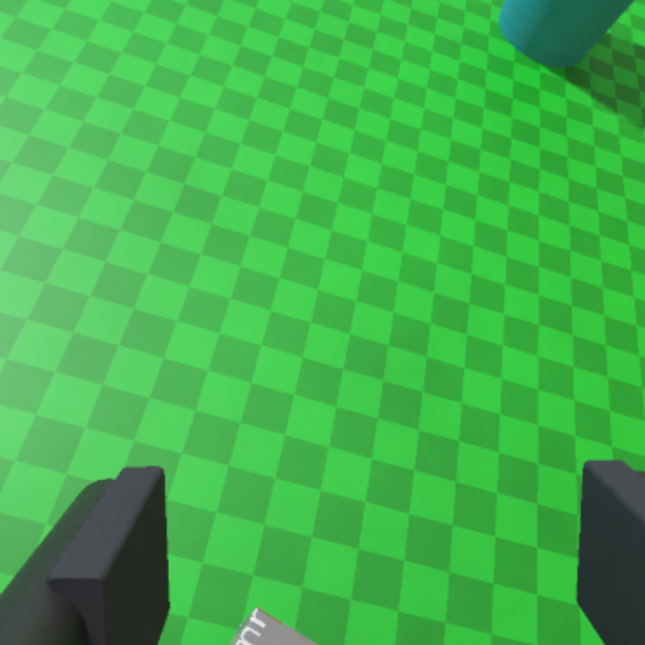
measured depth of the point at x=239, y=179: 0.258 m.
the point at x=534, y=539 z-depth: 0.215 m.
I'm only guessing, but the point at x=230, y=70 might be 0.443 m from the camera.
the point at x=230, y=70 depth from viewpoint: 0.287 m.
